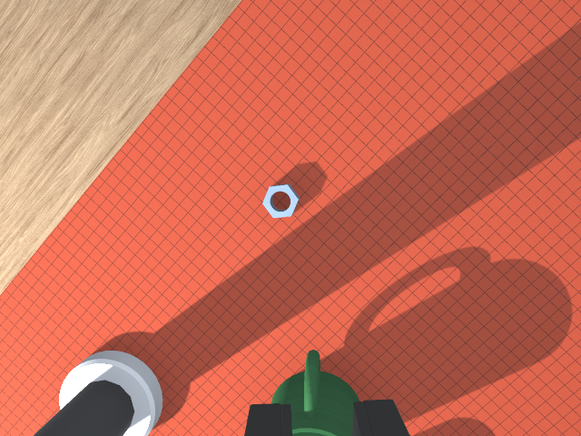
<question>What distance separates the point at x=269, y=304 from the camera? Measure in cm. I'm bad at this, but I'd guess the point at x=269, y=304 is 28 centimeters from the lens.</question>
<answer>38.8 cm</answer>
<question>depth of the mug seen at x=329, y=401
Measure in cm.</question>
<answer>34.7 cm</answer>
